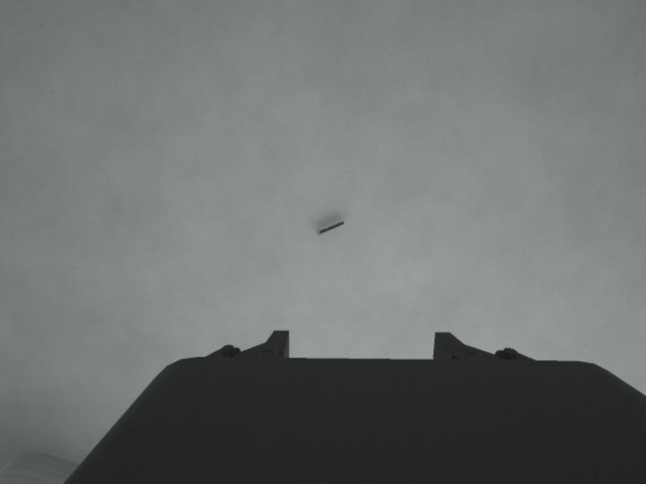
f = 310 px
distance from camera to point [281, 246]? 22.5 cm.
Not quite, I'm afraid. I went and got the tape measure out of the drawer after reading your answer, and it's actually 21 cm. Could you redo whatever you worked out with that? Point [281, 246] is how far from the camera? 21 cm.
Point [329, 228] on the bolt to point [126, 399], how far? 19.8 cm.
